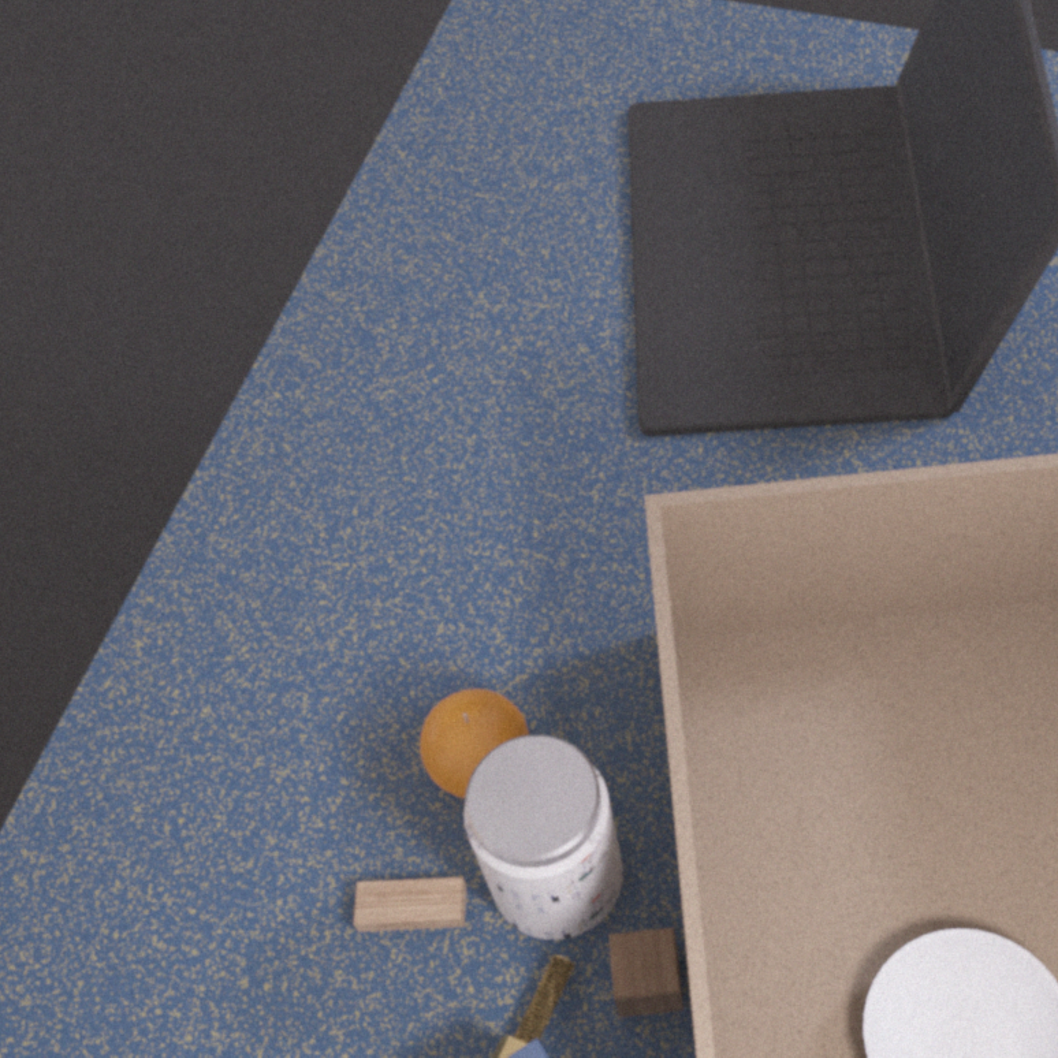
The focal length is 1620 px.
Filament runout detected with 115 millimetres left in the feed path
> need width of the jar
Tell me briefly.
For the jar, the width is 80 millimetres.
